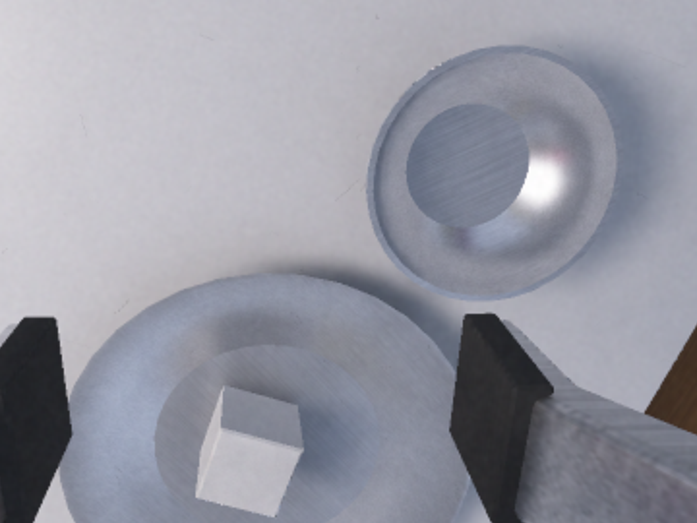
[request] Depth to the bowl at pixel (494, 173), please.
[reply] 317mm.
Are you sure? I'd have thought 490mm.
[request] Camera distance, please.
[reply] 317mm.
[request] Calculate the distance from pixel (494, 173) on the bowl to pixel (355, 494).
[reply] 198mm.
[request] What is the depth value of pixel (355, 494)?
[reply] 367mm.
